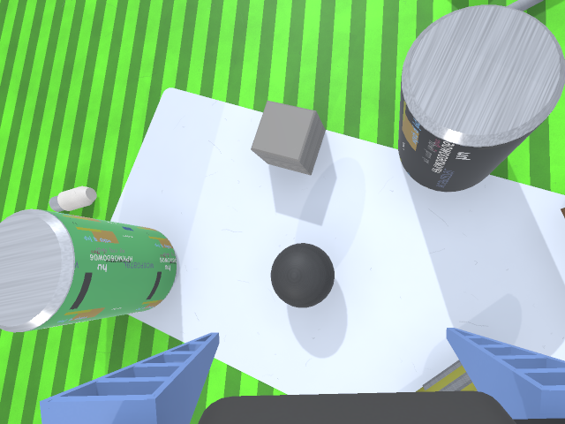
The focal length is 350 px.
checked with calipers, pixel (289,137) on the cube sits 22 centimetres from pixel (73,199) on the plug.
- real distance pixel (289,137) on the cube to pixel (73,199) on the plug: 22 centimetres.
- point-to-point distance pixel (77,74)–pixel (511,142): 42.1 centimetres.
